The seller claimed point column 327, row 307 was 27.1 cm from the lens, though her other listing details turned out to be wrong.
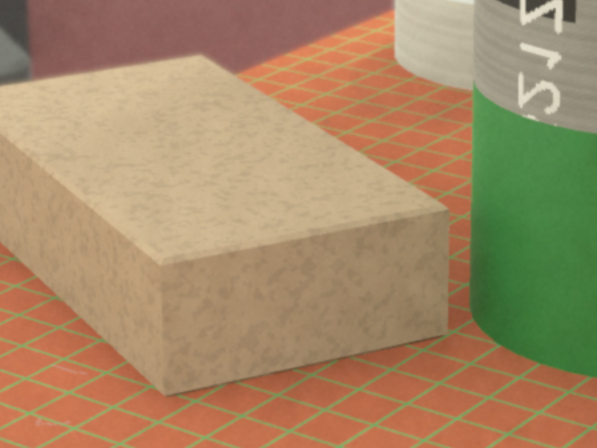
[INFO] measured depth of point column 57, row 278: 40 cm.
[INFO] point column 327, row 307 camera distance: 37.3 cm.
